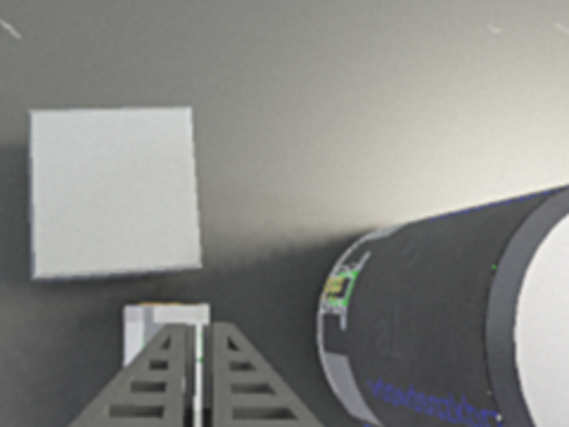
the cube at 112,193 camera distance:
0.197 m
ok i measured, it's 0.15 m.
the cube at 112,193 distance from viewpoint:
0.15 m
